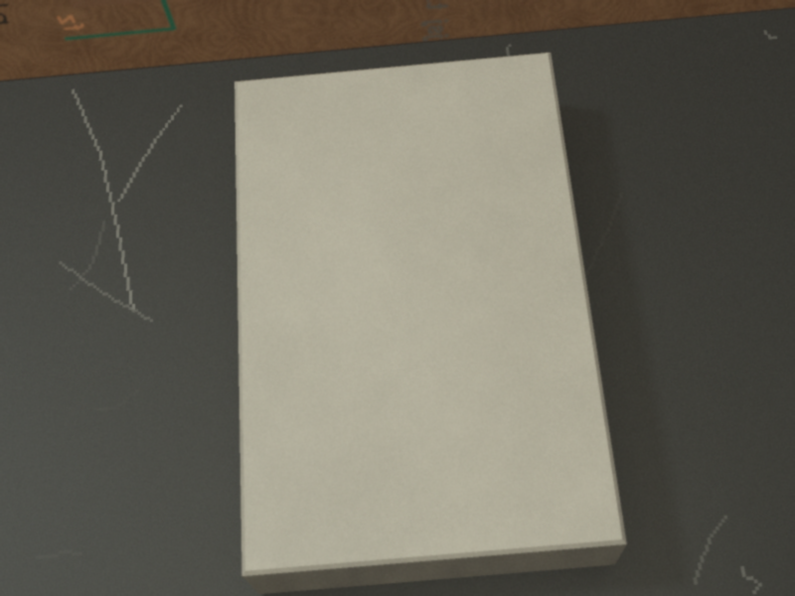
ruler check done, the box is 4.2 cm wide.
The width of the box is 4.2 cm.
